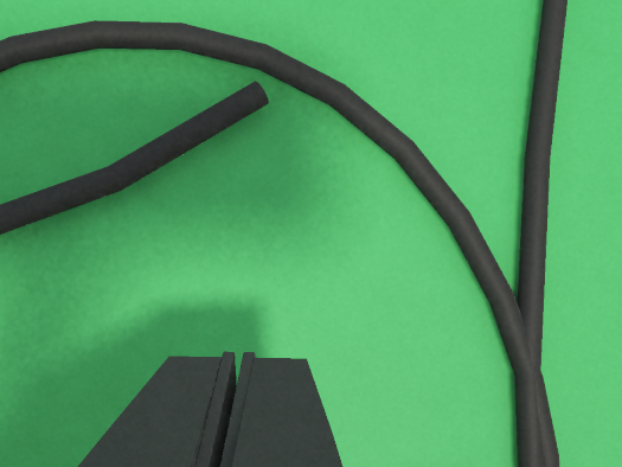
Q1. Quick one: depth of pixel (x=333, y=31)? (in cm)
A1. 11.6 cm

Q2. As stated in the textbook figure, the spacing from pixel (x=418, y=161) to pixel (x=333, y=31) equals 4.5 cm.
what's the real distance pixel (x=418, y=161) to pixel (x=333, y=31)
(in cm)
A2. 4.5 cm

